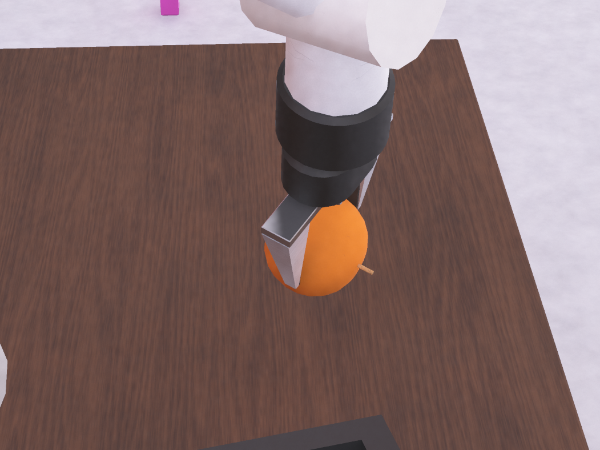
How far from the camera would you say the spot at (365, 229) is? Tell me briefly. Estimated at 87.6 cm.
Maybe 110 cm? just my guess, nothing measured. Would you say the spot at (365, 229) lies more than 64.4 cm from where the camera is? yes
